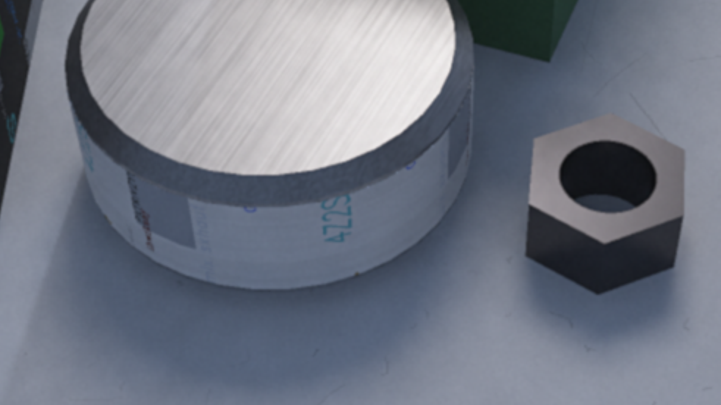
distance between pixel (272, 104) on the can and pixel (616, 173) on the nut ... 3.1 inches
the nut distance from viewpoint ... 14.8 inches
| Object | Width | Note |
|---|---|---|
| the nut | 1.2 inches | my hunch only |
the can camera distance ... 13.7 inches
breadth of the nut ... 1.3 inches
